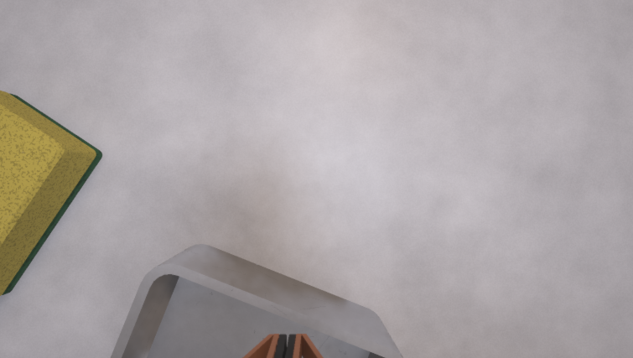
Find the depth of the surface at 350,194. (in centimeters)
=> about 22.4 cm
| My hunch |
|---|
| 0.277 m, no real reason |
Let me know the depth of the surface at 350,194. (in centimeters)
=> about 22.4 cm
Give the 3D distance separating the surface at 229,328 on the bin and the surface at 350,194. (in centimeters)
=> about 10.4 cm
